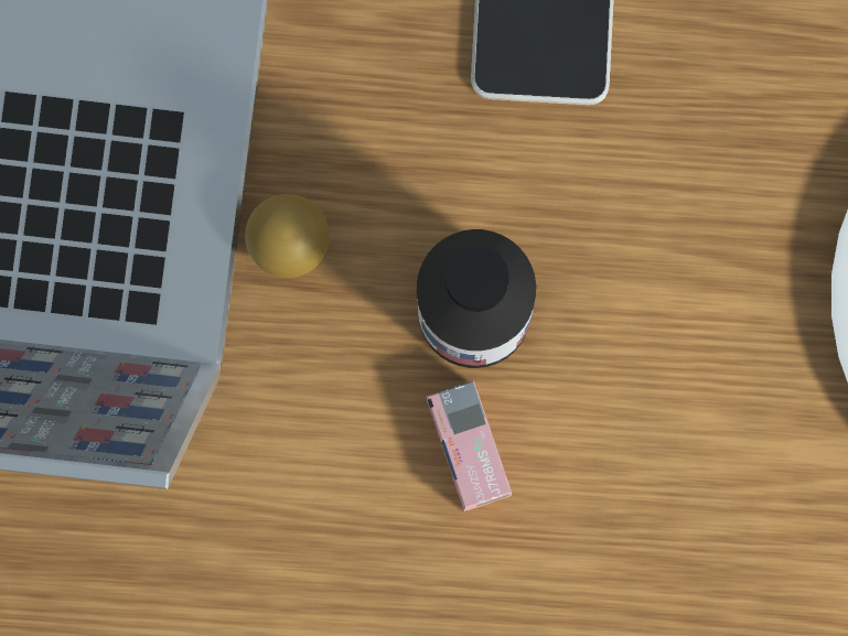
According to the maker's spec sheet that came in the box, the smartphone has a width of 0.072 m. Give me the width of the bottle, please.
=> About 0.06 m
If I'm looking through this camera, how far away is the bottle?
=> About 1.42 m
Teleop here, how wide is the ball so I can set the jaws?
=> About 0.04 m
